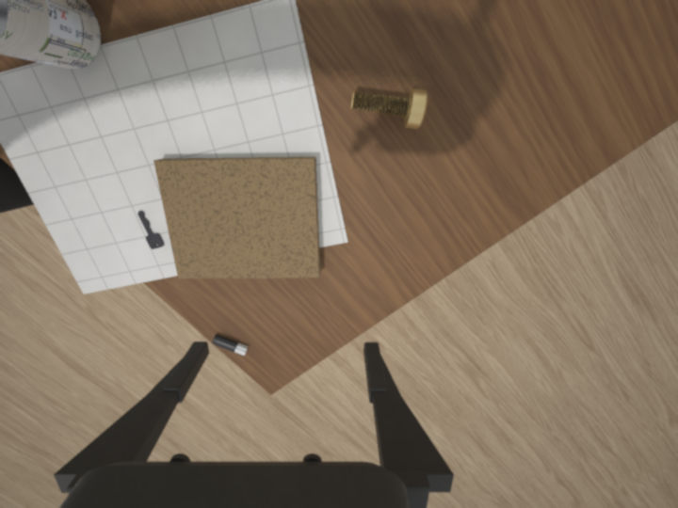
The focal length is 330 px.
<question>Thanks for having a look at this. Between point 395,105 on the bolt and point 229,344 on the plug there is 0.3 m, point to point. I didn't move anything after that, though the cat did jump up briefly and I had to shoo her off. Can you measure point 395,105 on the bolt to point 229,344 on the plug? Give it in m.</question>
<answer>0.3 m</answer>
